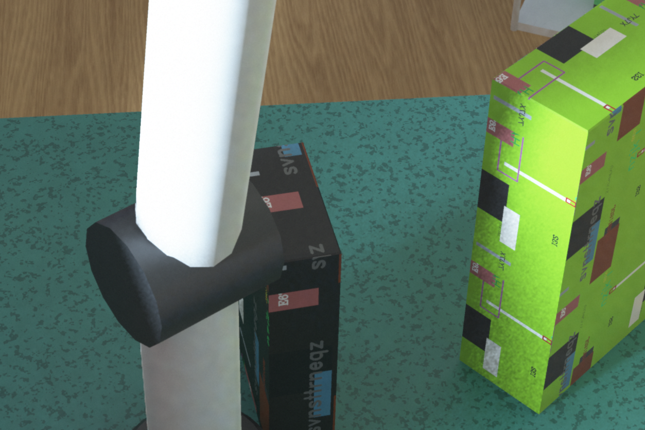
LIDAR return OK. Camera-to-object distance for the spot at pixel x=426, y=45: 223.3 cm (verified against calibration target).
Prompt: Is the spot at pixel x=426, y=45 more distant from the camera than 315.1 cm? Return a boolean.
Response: false

